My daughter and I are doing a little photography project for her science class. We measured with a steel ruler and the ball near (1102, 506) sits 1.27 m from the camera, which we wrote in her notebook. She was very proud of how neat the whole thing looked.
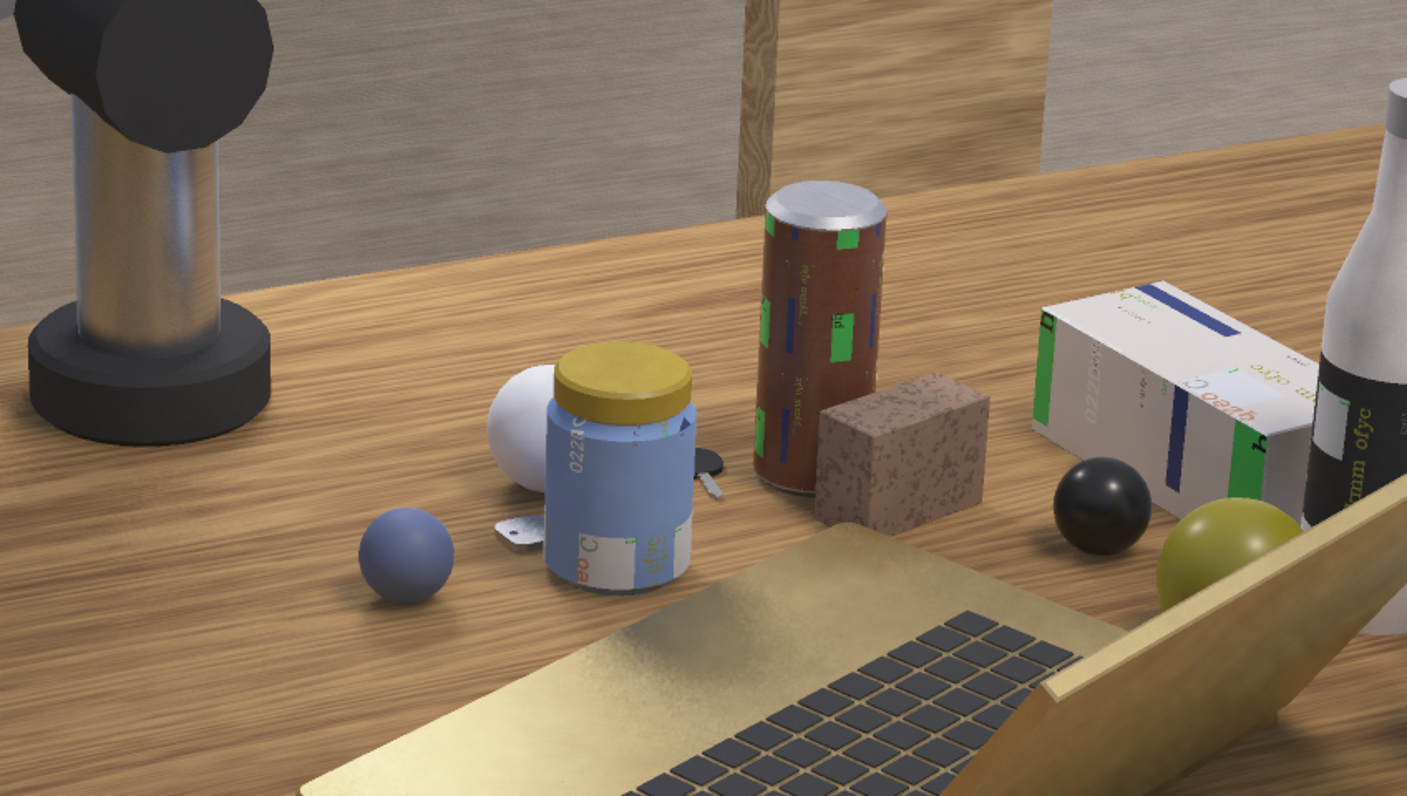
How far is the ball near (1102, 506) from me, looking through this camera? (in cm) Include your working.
Depth = 127.0 cm (your figure)
Answer: 127.0 cm
